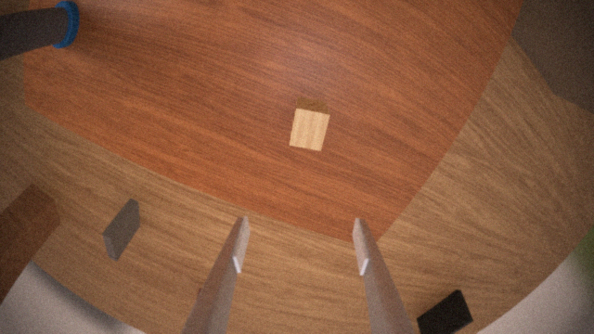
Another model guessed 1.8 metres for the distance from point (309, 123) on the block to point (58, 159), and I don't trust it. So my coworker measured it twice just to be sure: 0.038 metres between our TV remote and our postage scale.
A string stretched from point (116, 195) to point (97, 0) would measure 1.393 metres.
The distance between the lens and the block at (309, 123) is 0.27 metres.
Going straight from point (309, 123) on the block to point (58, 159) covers 1.936 metres.
